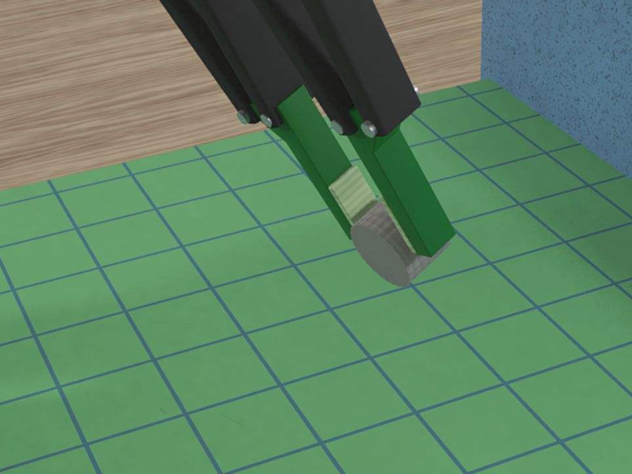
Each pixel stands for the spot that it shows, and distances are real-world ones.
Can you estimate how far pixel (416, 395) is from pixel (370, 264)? 7.7 inches.
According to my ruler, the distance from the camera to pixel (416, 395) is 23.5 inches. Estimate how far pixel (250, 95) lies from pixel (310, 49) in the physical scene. 1.7 inches.
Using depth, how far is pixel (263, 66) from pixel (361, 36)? 2.3 inches.
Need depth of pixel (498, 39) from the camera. 33.8 inches.
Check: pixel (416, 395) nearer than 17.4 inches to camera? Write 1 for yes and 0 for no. 0
